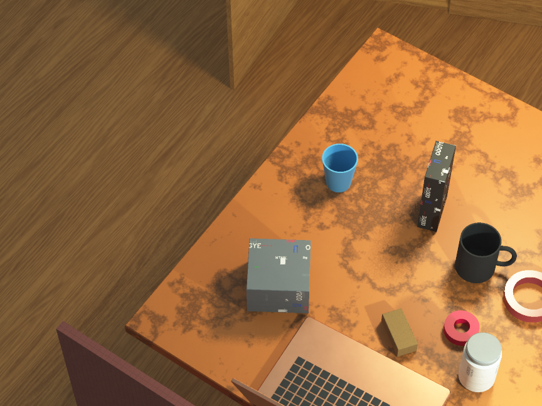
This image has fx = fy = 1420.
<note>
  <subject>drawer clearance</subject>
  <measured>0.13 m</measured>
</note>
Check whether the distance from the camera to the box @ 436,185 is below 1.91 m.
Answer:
no
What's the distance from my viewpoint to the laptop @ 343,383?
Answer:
The camera sees the laptop @ 343,383 at a depth of 2.78 m.
